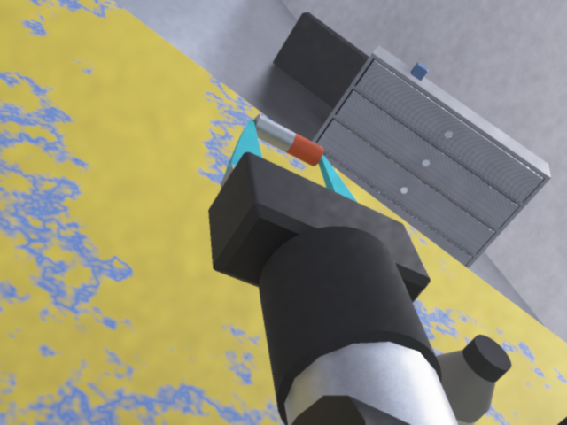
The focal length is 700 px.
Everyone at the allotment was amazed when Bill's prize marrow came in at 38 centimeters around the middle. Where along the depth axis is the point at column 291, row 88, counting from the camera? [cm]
372.6
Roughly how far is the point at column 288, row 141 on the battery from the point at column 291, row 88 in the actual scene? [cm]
332.5
